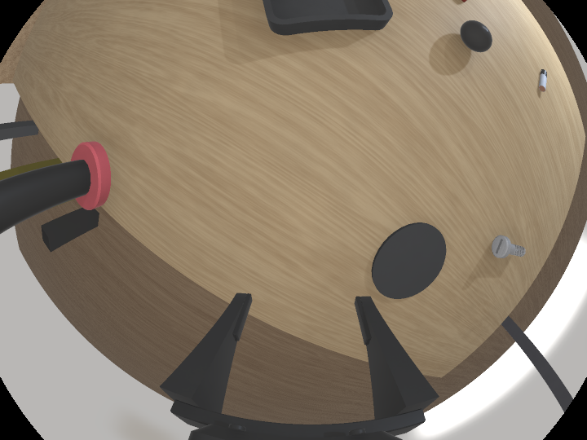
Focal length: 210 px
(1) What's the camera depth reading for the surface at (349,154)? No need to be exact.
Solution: ~17 centimeters.
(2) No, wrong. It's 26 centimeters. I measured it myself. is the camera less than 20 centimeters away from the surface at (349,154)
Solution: No.
